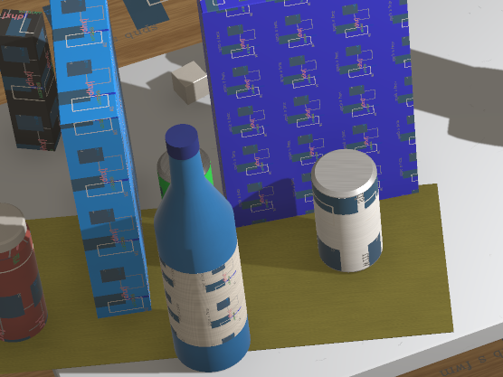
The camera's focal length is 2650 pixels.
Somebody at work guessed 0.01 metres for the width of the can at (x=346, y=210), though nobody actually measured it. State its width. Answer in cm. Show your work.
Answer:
Distance from the camera ≈ 265.2 cm
Edges: (315, 213), (379, 208)
Size in pixels = √((379 − 315)² + (213 − 208)²) = 64 px
Physical size = distance from the camera × size in pixels ÷ focal length = 265.2 × 64 ÷ 2650 = 6.4 cm
